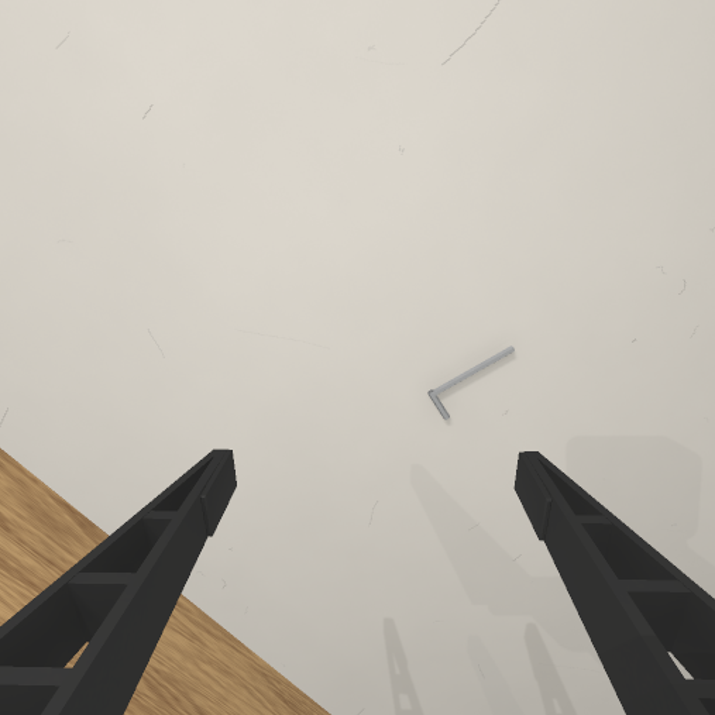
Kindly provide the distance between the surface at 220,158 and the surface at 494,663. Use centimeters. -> I get 31.2 centimetres.
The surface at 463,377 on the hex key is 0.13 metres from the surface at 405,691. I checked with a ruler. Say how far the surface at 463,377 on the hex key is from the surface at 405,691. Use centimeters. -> 13 centimetres
